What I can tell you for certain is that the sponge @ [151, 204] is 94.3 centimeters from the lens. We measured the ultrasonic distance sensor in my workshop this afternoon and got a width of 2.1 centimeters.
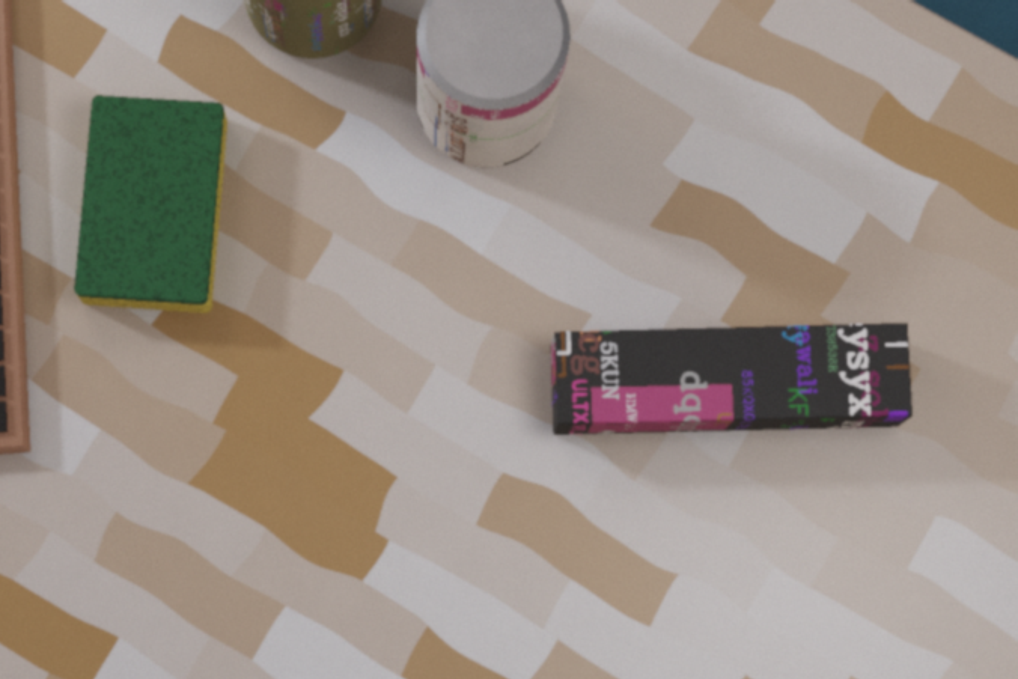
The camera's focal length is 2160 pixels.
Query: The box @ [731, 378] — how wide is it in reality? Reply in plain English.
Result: 4.4 centimeters wide.
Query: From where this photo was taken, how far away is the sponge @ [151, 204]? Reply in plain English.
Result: From what you told me, 94.3 centimeters.
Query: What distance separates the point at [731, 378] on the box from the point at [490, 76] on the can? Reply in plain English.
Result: It comes to 16.5 centimeters.
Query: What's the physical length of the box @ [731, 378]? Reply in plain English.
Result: 15 centimeters.
